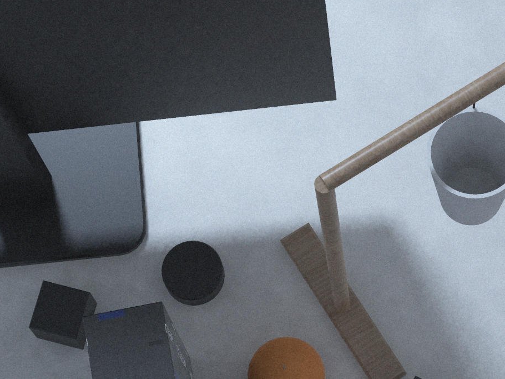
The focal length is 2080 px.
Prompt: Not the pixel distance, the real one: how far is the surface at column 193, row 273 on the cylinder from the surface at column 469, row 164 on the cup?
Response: Around 0.33 m, point to point.

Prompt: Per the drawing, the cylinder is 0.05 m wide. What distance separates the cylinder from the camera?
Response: The camera is 1.72 m from the cylinder.

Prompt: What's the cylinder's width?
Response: The answer is 0.05 m.

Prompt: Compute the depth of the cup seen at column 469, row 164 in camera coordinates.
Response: The camera is 1.5 m from the cup seen at column 469, row 164.

